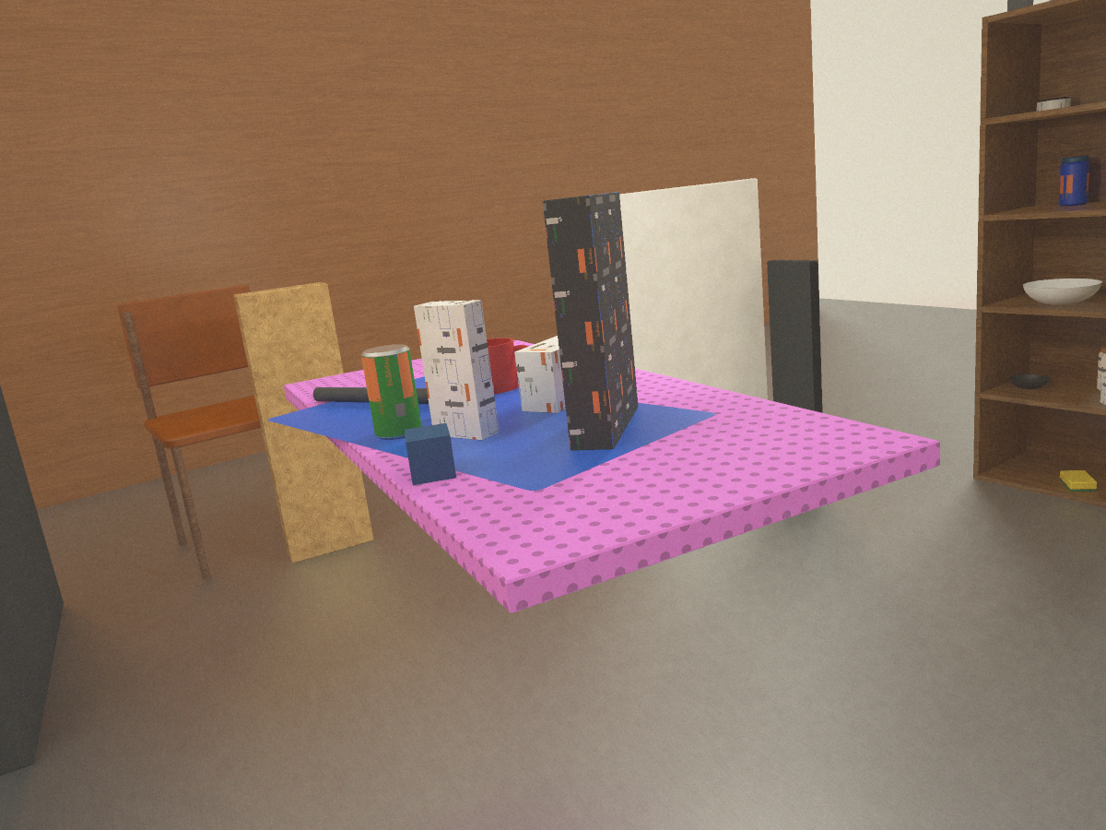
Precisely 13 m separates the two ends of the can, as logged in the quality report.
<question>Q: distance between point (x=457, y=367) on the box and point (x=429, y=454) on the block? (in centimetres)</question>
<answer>17.5 centimetres</answer>
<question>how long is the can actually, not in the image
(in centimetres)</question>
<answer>I think there's been a mix-up: it looks like 12.7 centimetres, not 13 m.</answer>
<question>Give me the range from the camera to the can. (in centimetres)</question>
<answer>110.8 centimetres</answer>
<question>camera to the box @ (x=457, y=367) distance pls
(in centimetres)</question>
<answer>106.4 centimetres</answer>
